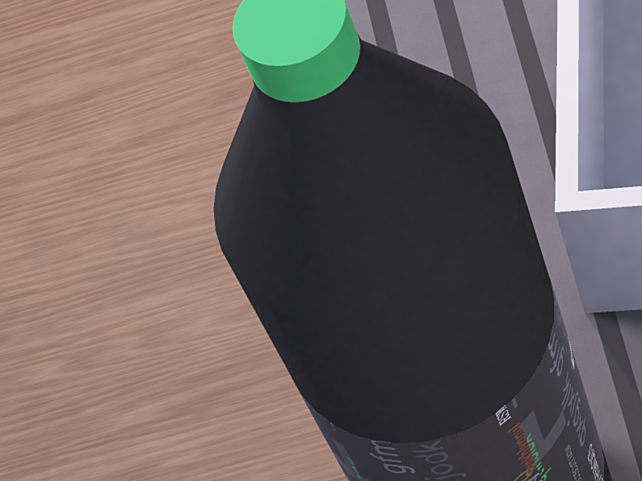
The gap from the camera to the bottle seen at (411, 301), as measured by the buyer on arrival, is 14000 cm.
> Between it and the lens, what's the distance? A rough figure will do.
It looks closer to 57 cm, so I'd double-check that 14000 cm.
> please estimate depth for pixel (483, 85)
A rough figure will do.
90 cm
